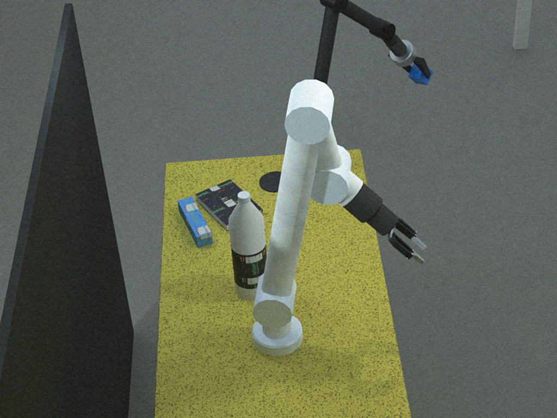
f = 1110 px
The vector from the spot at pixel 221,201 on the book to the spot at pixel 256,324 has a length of 0.52m.
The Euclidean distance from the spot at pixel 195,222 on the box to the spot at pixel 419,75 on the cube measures 0.85m.
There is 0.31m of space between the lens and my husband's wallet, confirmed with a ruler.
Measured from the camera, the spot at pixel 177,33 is 5.36m away.
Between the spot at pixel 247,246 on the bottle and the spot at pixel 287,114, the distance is 0.56m.
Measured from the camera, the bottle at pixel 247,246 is 2.73m away.
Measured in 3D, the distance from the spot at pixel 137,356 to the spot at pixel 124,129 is 1.35m.
